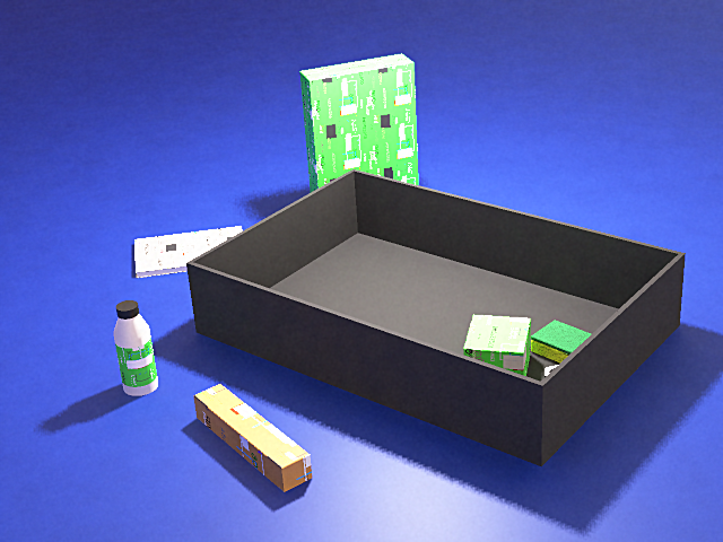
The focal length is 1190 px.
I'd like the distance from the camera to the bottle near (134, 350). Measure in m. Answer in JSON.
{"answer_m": 1.63}
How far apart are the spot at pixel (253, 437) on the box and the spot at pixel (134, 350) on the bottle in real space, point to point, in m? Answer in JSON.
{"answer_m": 0.24}
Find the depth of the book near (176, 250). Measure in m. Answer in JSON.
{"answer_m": 2.03}
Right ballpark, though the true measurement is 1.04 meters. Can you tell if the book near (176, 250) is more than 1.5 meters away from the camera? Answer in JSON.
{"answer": false}
